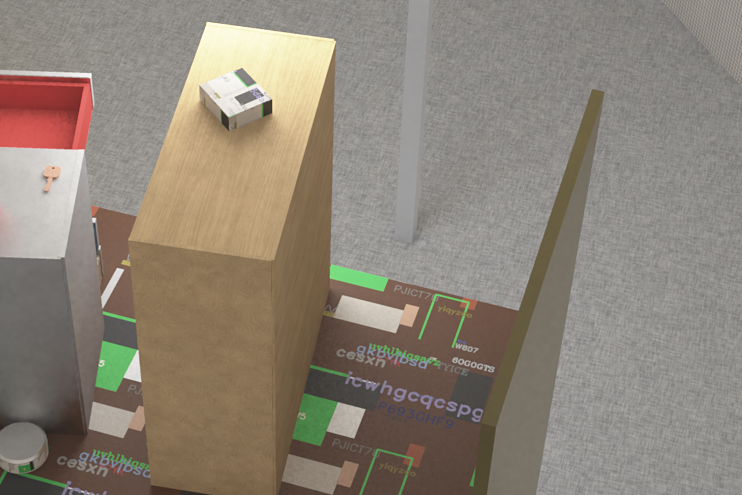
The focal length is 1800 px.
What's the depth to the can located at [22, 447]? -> 2.89 meters.
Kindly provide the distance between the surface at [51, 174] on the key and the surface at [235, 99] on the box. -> 0.33 meters.
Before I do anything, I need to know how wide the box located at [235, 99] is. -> 0.08 meters.
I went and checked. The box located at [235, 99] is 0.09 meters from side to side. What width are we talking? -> 0.09 meters.
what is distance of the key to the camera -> 3.01 meters.
